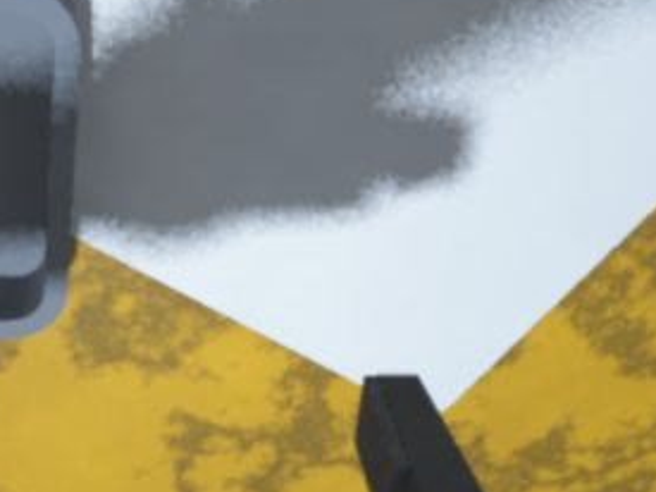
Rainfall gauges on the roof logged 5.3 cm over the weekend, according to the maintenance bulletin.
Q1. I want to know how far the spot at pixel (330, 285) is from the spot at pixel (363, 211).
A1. From the spot at pixel (330, 285) to the spot at pixel (363, 211) it is 2.7 cm.

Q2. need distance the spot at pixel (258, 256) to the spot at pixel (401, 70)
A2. The Euclidean distance from the spot at pixel (258, 256) to the spot at pixel (401, 70) measures 6.7 cm.

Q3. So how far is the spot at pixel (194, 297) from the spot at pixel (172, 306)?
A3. Going straight from the spot at pixel (194, 297) to the spot at pixel (172, 306) covers 0.7 cm.

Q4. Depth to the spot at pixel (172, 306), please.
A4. The distance from the camera to the spot at pixel (172, 306) is 23.6 cm.

